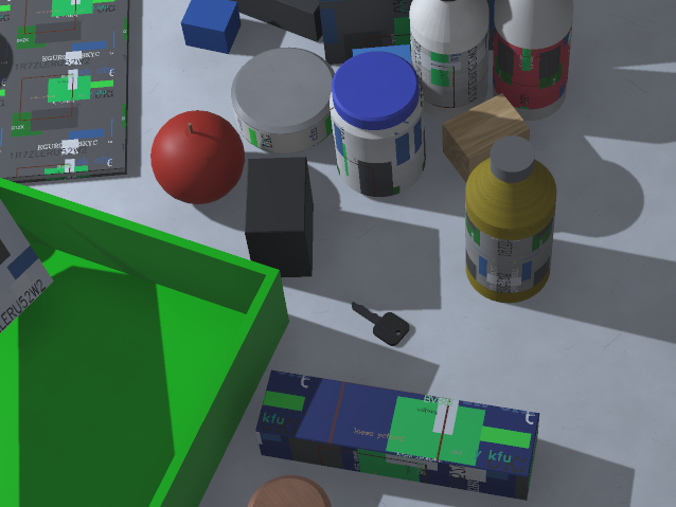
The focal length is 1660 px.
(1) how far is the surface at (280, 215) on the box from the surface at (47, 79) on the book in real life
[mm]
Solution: 274 mm
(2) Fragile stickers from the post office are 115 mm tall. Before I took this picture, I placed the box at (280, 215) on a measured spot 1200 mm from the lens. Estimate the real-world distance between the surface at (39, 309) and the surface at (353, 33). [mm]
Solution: 330 mm
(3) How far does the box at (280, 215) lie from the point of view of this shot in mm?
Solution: 1200 mm
